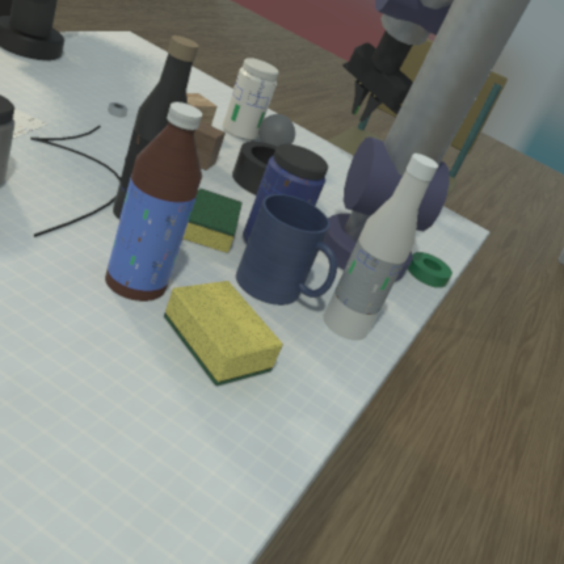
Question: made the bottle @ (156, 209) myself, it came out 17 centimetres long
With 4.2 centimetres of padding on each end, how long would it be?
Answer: 25.4 centimetres

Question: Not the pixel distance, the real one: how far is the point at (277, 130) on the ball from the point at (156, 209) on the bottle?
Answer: 43 centimetres

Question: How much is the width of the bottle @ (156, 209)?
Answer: 4.9 centimetres

